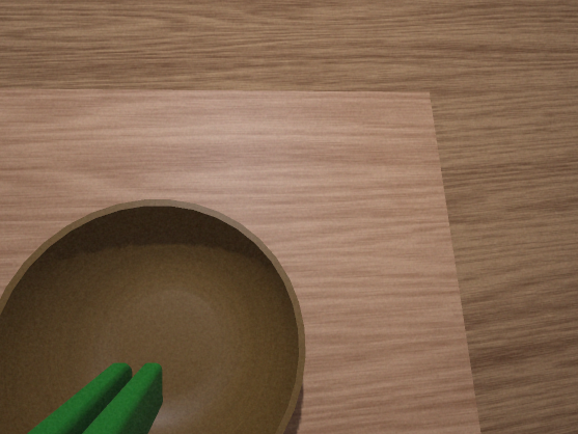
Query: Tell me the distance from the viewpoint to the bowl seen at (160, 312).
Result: About 0.187 m from the camera.
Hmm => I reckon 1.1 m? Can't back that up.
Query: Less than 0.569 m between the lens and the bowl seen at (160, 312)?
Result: Yes.
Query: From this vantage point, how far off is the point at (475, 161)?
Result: Somewhere near 0.233 m.
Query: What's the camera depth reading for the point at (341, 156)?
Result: The depth is 0.223 m.
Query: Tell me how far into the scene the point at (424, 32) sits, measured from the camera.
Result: 0.252 m from the camera.
